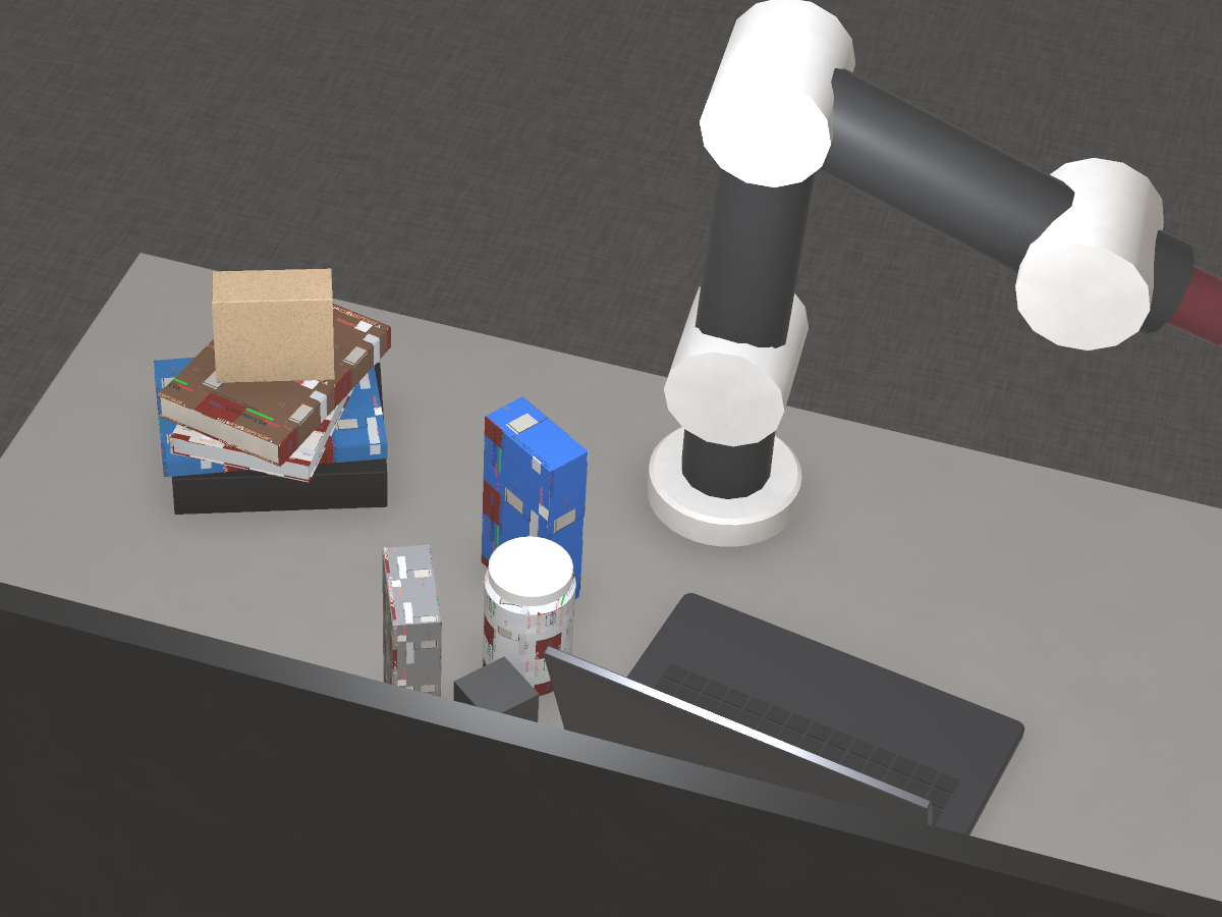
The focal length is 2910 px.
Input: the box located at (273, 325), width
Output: 0.1 meters
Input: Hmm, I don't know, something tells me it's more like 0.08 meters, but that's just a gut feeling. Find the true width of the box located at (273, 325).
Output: 0.1 meters
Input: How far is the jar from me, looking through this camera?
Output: 2.36 meters
